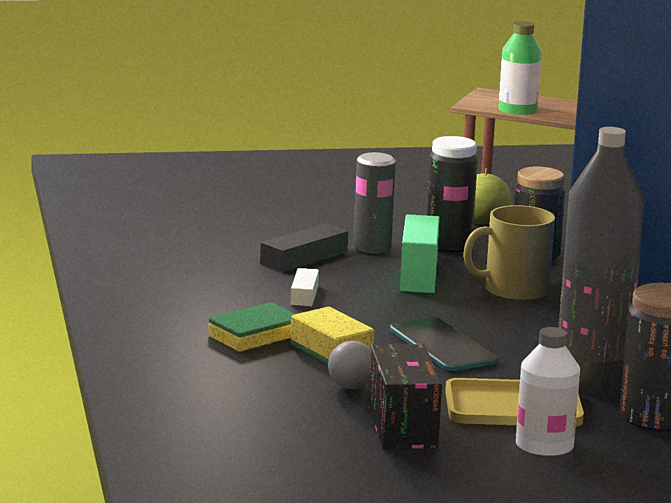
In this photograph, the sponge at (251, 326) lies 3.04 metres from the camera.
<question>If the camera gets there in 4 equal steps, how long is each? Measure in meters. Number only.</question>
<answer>0.76</answer>
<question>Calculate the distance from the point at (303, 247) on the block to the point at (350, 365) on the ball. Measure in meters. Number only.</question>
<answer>0.5</answer>
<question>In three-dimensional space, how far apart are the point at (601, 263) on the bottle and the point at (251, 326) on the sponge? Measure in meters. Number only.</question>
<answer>0.5</answer>
